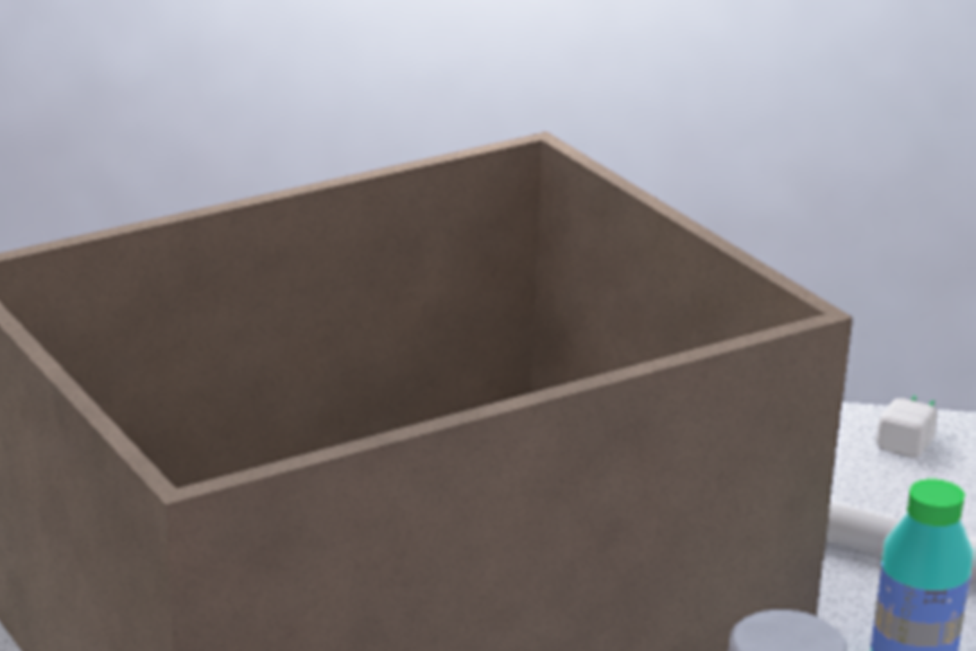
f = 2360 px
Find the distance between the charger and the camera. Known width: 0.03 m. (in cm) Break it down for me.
Physical size = 3.0 cm, as given
Opposite edges: (880, 418), (933, 432)
Size in the image = sqrt((933 - 880)^2 + (432 - 418)^2) = 55 px
Depth = focal length * physical size / size in the image = 2360 * 3.0 / 55 = 128.7 cm
